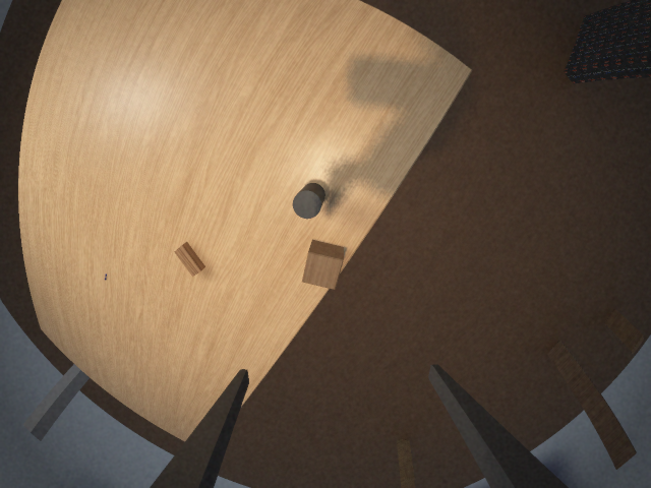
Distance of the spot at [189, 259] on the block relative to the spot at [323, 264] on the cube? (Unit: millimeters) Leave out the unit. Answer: 204
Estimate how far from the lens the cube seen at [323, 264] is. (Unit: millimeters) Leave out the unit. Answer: 308
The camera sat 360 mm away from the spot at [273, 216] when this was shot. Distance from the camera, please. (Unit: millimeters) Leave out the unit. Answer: 360
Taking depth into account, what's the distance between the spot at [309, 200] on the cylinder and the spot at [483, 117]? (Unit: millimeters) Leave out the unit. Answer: 1136
